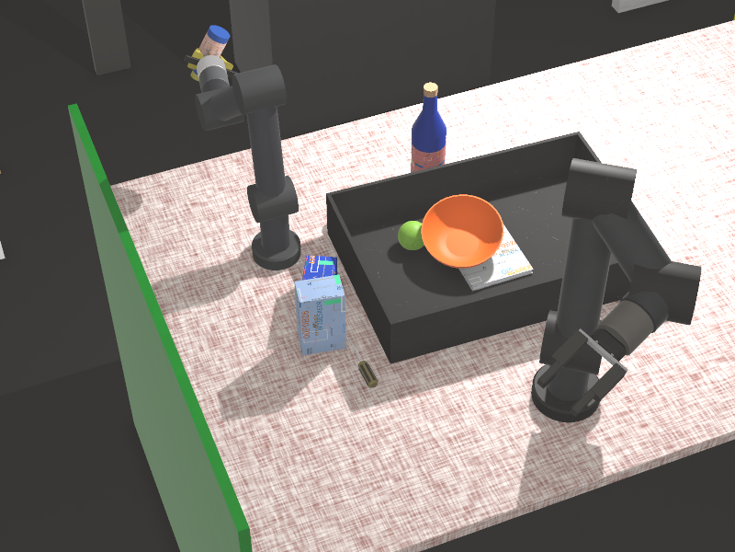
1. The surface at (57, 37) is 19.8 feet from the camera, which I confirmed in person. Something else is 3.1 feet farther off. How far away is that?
That comes to 22.9 feet.
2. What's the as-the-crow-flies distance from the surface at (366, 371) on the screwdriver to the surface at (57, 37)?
As the crow flies, the surface at (366, 371) on the screwdriver to the surface at (57, 37) is 10.9 feet.
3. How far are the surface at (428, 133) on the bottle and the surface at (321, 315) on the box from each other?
Straight-line distance, the surface at (428, 133) on the bottle to the surface at (321, 315) on the box: 2 feet.
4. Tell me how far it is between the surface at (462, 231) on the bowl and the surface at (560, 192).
The Euclidean distance from the surface at (462, 231) on the bowl to the surface at (560, 192) measures 1.1 feet.
